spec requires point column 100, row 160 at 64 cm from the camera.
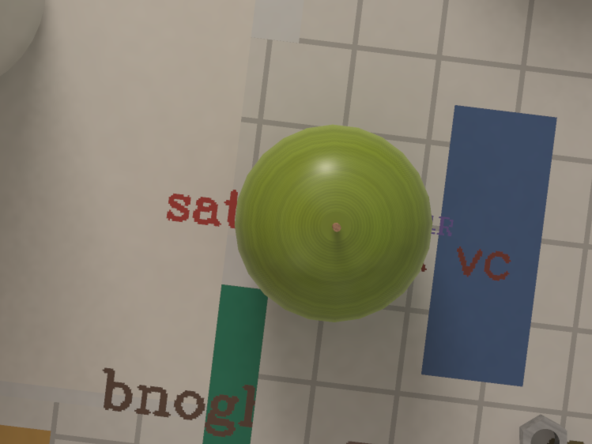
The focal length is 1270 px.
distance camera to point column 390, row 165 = 42 cm
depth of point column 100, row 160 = 47 cm
